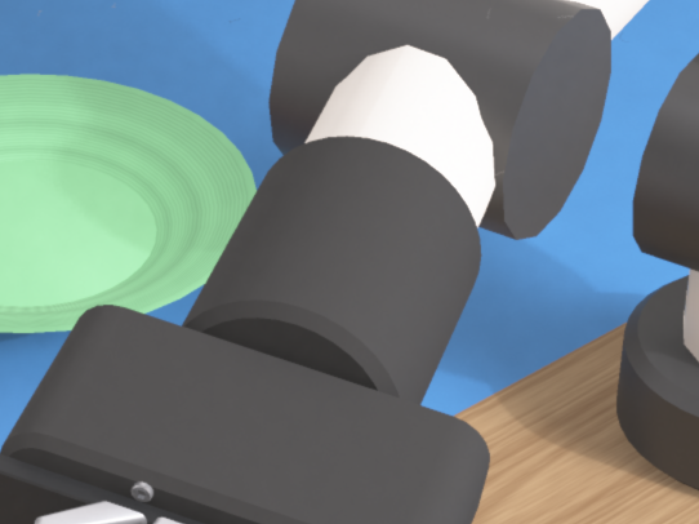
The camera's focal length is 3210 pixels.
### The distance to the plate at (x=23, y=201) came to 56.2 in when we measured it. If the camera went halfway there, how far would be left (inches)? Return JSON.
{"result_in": 28.1}

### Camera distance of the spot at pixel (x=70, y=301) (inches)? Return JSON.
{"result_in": 53.8}

